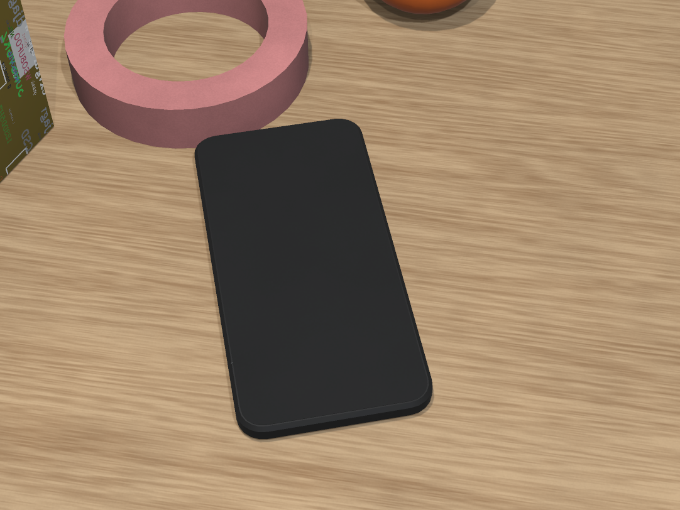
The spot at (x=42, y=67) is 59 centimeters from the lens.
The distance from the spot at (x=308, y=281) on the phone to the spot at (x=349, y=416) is 6.5 centimeters.
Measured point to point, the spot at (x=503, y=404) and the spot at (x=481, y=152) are 13.2 centimeters apart.
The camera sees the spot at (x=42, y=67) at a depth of 59 centimeters.
